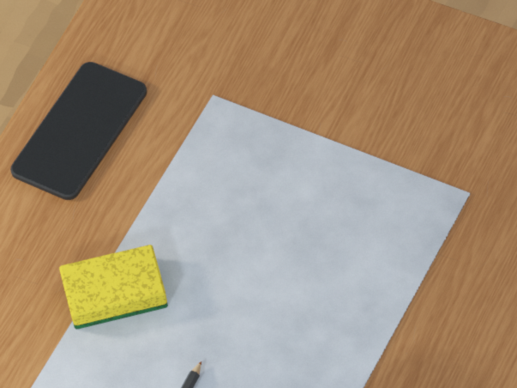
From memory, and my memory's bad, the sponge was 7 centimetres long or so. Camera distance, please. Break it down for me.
Actual span ≈ 8.7 cm
Opposite edges: (67, 298), (160, 275)
Span in pixels = √((160 - 67)² + (298 - 275)²) = 96 px
Focal length ≈ 2750 px
Depth = focal length × actual span / span in pixels = 2750 × 8.7 / 96 = 249.2 cm
